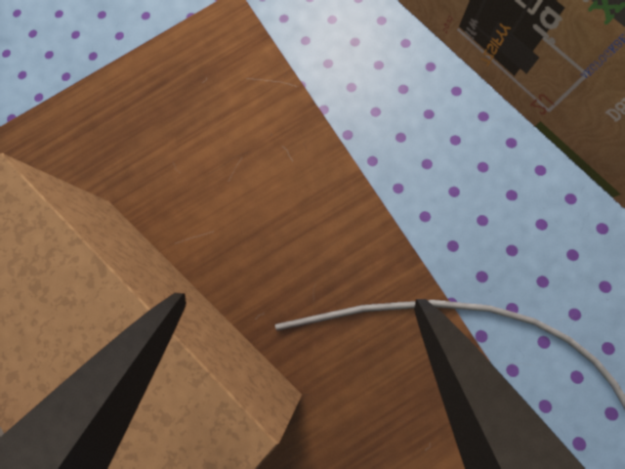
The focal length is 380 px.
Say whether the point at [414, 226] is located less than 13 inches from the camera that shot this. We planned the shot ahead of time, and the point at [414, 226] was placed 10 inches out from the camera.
yes
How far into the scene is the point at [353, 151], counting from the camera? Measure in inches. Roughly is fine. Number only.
11
